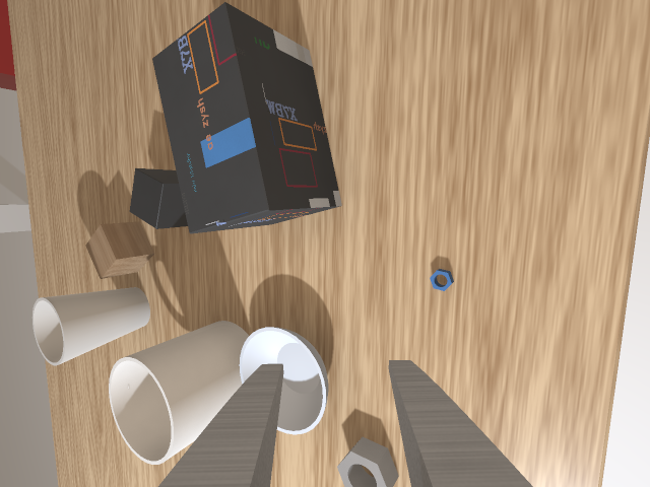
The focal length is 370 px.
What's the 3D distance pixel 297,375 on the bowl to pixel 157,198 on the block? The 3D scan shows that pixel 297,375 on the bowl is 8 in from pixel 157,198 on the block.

8 in.

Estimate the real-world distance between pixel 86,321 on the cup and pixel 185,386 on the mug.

About 6.5 in.

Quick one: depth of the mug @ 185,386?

About 11.2 in.

